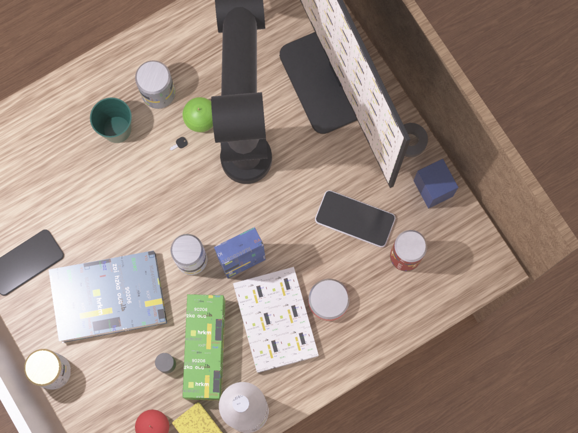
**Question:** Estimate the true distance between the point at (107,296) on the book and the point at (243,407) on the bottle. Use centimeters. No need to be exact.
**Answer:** 47

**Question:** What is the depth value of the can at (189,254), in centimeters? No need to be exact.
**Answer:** 233

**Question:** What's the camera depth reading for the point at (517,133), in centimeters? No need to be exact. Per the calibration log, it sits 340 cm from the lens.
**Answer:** 340

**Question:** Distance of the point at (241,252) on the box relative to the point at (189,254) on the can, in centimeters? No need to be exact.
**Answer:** 12

